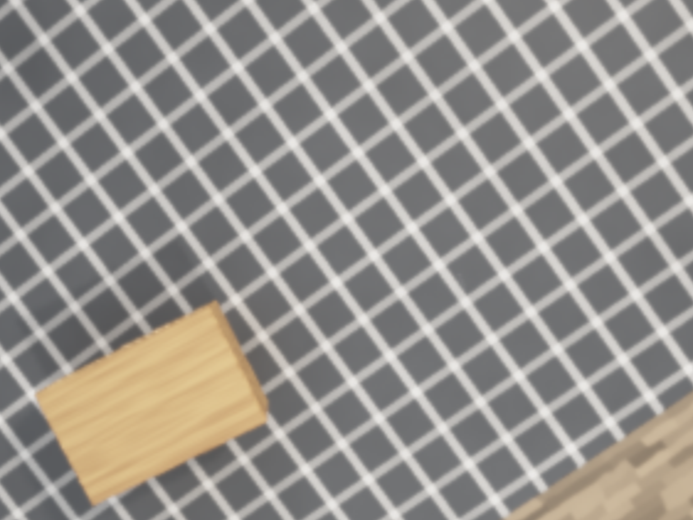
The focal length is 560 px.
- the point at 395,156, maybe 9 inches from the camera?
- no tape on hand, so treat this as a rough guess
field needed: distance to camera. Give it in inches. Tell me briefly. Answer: Around 11.8 inches.
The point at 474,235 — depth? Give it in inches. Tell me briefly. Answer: The point at 474,235 sits about 12 inches away.
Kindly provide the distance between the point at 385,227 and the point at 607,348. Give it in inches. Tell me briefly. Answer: I get 5.1 inches.
